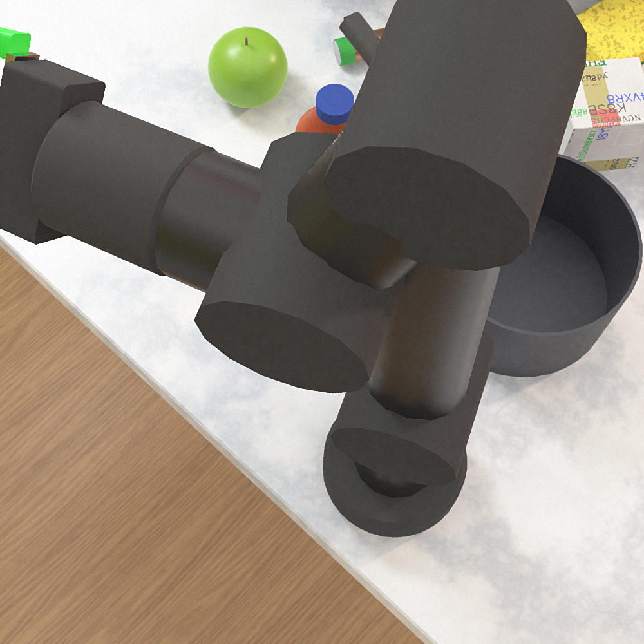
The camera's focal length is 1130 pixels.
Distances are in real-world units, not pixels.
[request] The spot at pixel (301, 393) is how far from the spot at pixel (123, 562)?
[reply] About 81.8 cm
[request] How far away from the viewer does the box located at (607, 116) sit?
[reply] About 98.3 cm
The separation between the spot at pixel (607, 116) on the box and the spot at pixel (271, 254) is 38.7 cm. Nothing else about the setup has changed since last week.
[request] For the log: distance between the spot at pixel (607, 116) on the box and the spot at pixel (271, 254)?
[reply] 38.7 cm
